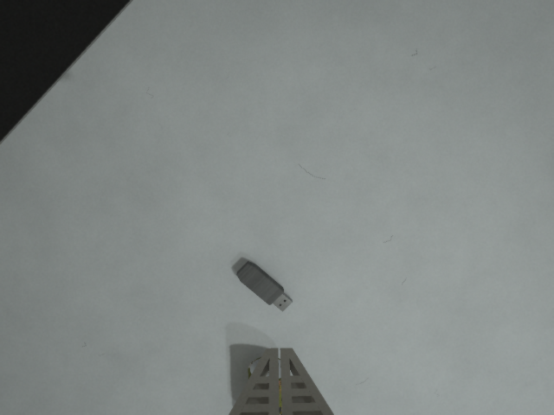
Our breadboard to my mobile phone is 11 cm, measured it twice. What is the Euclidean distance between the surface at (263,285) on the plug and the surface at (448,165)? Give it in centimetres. It's about 16.9 cm.
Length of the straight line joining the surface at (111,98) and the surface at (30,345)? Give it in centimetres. ~22.3 cm
